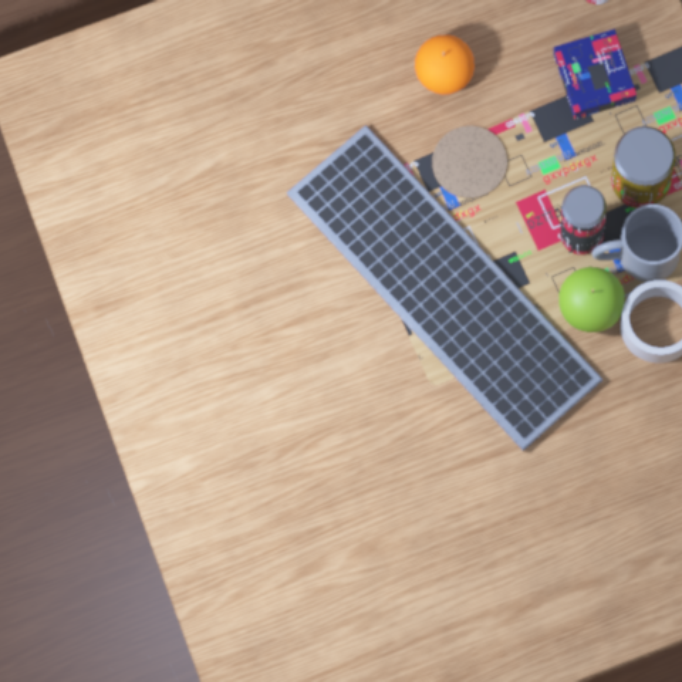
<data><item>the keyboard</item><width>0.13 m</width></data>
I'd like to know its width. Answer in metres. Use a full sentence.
Edge to edge, the keyboard spans 0.13 m.
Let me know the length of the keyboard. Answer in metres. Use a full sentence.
The true length of the keyboard, not its pixel size, is 0.44 m.
